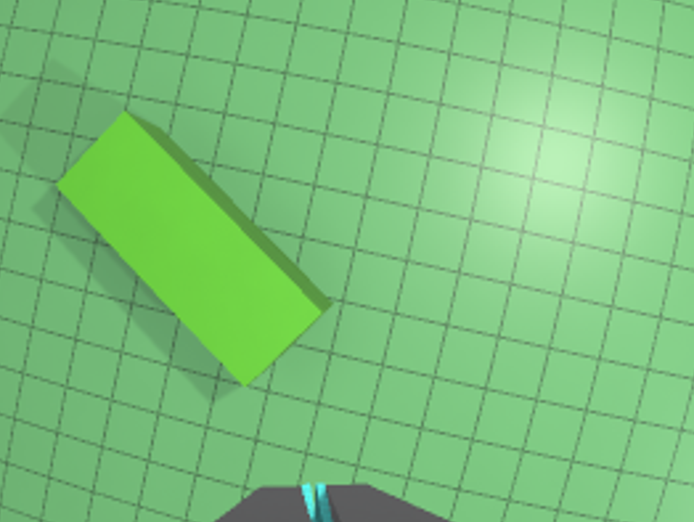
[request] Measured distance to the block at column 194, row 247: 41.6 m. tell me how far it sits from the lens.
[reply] Roughly 41.6 centimetres. The 41.6 m figure must have the wrong number or unit.
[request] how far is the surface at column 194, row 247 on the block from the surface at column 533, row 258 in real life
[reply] Straight line: 18.5 centimetres.
